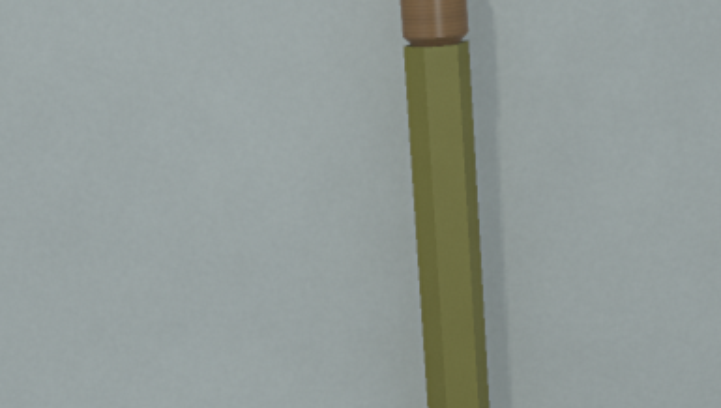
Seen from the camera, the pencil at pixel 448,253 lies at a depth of 12 cm.
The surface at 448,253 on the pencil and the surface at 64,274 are 4 cm apart.
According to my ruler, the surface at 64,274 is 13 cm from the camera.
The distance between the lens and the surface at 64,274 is 13 cm.
